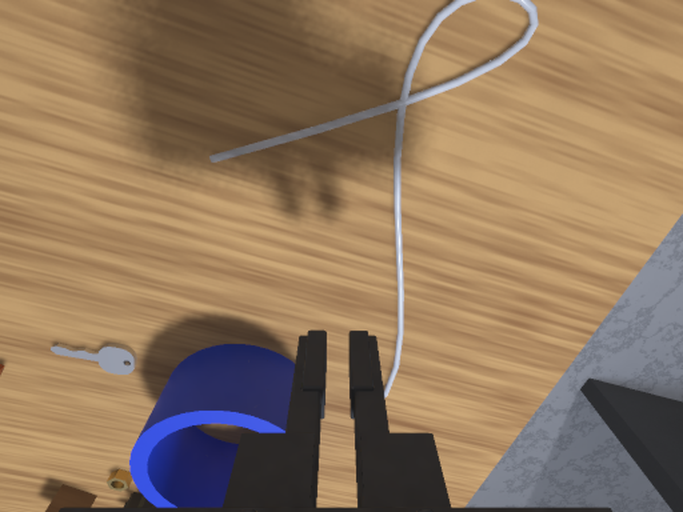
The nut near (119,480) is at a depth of 263 mm.
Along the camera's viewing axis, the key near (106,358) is 221 mm out.
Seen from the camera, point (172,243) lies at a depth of 195 mm.
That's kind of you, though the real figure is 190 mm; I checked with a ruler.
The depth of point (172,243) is 190 mm.
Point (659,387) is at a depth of 1173 mm.
